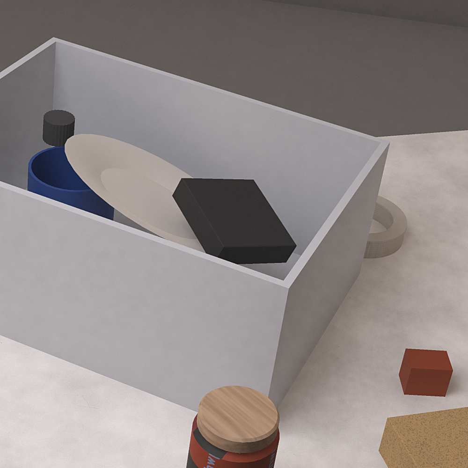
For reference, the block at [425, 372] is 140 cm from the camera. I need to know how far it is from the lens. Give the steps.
Distance = 140.0 cm (as stated)
So the depth is 140.0 cm.
